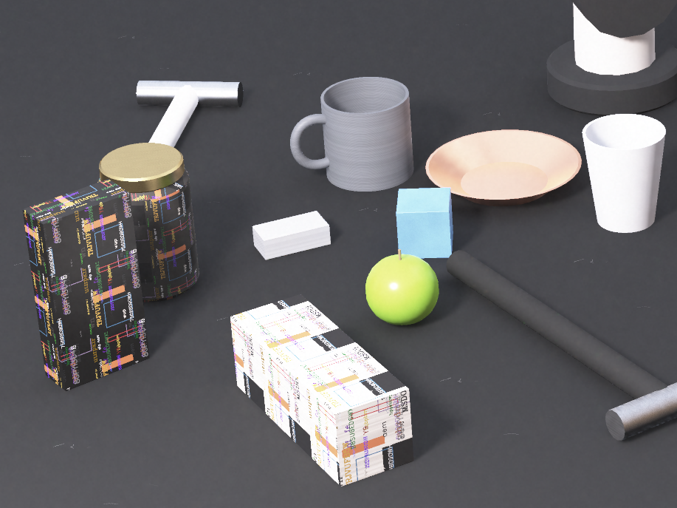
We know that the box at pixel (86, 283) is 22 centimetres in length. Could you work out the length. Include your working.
Actual size = 22.0 cm, as given
Answer: 22.0 cm
